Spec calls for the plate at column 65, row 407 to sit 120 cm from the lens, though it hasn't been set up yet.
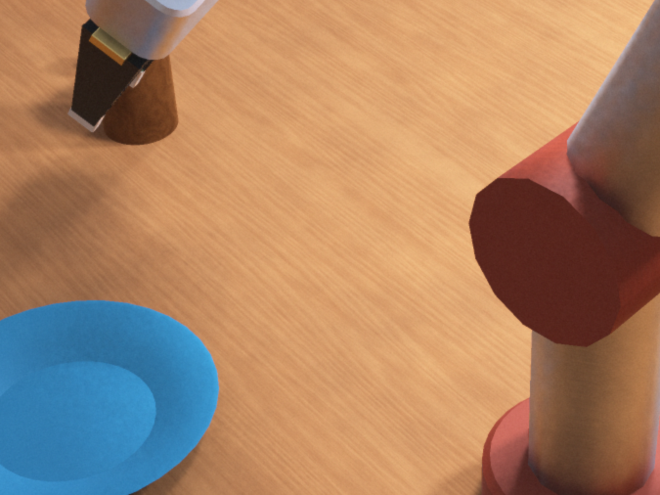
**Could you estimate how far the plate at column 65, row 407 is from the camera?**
91.4 cm

